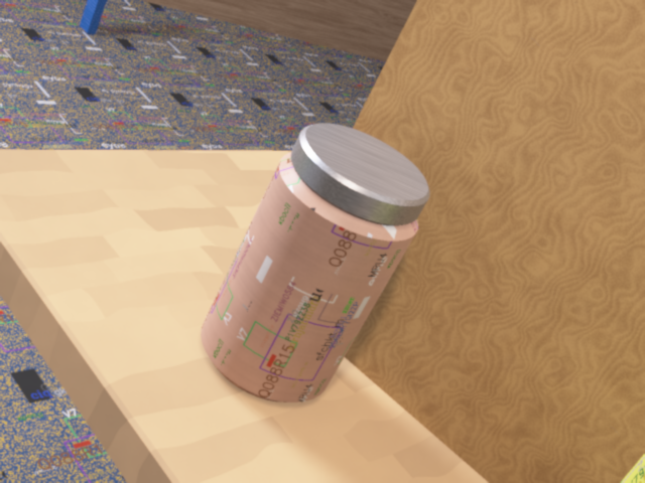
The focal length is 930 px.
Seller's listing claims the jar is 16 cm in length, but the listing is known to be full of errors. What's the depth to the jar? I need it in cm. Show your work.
Real span ≈ 14.5 cm
Edges: (250, 393), (377, 139)
Span in pixels = √((377 − 250)² + (393 − 139)²) = 284 px
Depth = focal length × real span ÷ span in pixels = 930 × 14.5 ÷ 284 = 47.5 cm
